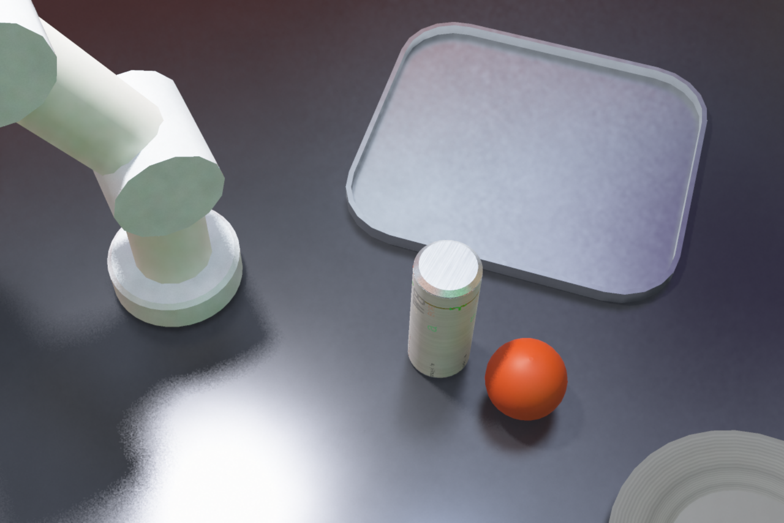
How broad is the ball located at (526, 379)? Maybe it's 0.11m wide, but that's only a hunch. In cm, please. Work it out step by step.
Depth ≈ 88.5 cm
Edges: (485, 379), (567, 379)
Span in the image = 567 - 485 = 82 px
Focal length ≈ 1110 px
Real span = depth × span in the image / focal length = 88.5 × 82 / 1110 = 6.5 cm
